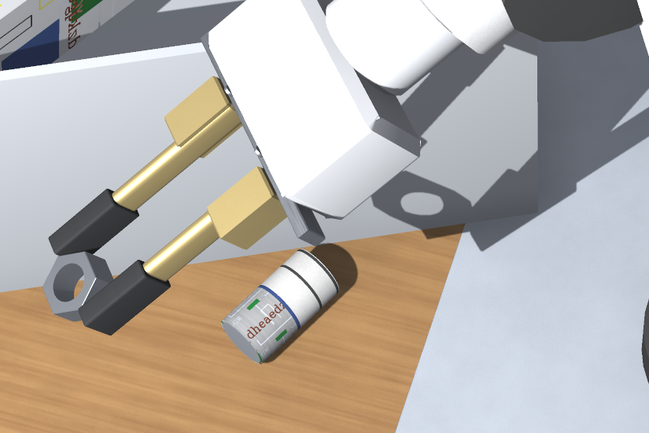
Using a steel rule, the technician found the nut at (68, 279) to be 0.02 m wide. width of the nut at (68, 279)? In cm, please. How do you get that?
True size = 2.0 cm (from the question)
There's nothing to calculate: the width is 2.0 cm.
